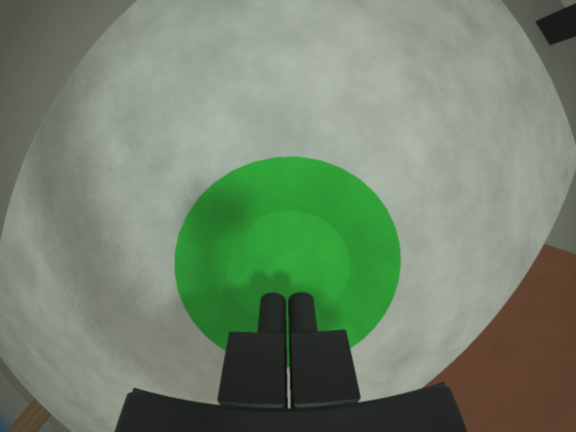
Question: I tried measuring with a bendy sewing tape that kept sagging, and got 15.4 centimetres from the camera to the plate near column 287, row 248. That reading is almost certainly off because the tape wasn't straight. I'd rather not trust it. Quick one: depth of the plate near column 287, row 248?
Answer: Approx. 16.4 centimetres.

